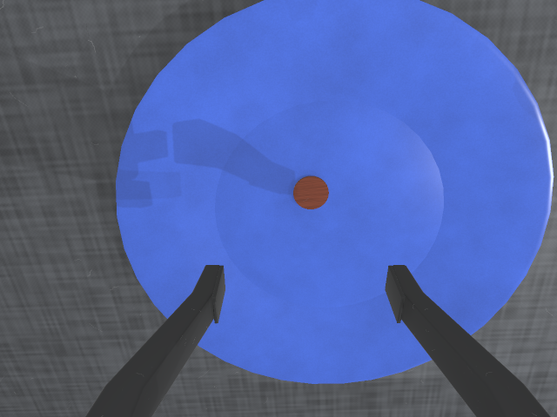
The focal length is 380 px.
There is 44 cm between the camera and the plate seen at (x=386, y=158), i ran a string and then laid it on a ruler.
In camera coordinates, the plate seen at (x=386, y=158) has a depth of 44 cm.
